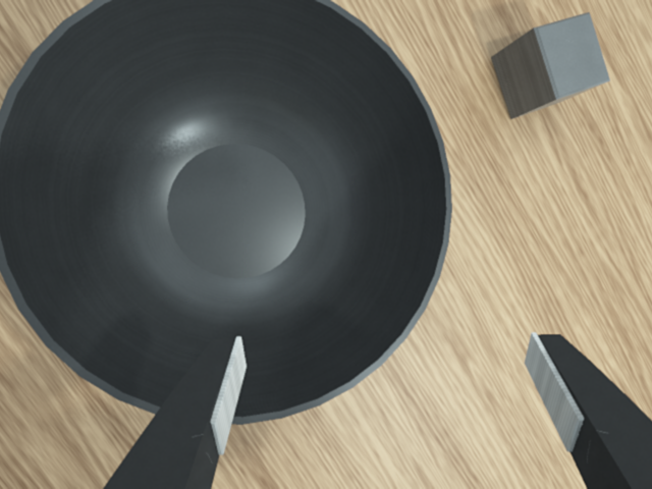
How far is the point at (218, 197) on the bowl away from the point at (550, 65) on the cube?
about 20.2cm
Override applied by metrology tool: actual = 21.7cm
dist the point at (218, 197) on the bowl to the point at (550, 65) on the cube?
21.7cm
